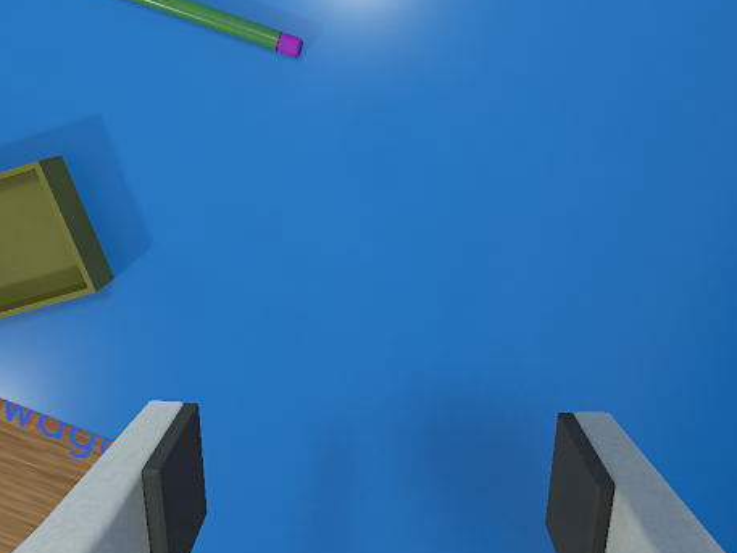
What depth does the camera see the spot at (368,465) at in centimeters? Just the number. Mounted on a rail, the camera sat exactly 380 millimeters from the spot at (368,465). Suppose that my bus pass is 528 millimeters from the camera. 38
